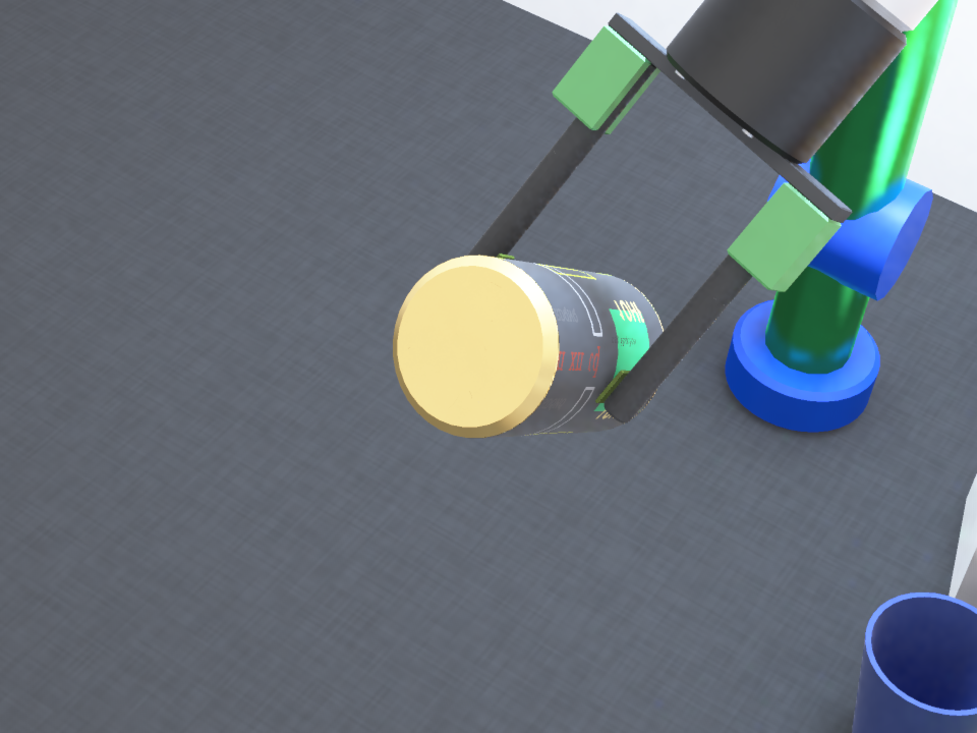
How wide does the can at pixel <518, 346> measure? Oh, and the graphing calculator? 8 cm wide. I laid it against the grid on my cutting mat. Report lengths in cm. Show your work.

Depth ≈ 68.2 cm
Opposite edges: (512, 436), (538, 264)
Span in the image = √((538 − 512)² + (436 − 264)²) = 174 px
Focal length ≈ 1880 px
Physical span = depth × span in the image / focal length = 68.2 × 174 / 1880 = 6.3 cm
